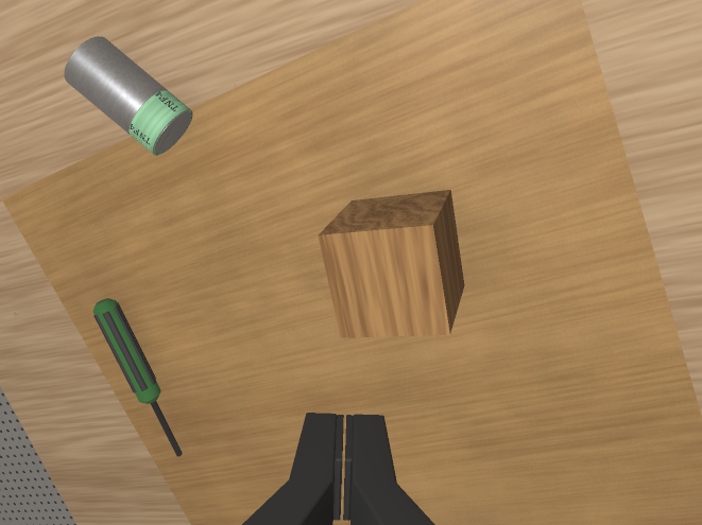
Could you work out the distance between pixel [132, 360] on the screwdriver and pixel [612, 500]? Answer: It comes to 256 mm.
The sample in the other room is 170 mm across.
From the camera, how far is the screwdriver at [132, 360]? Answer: Looks like 333 mm.
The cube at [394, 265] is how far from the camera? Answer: Maybe 227 mm.
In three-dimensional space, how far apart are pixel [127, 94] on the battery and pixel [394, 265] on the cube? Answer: approx 135 mm
